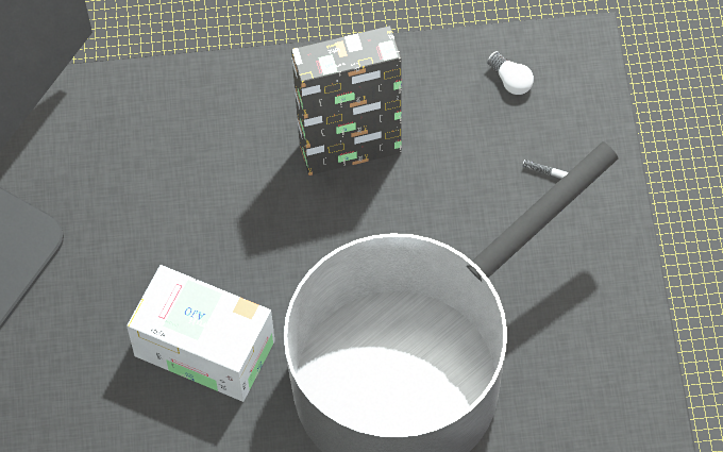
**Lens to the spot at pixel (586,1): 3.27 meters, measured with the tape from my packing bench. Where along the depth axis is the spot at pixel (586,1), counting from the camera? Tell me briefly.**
3.27 meters from the camera.

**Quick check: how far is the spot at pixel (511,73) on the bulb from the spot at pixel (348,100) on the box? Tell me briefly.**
0.21 meters

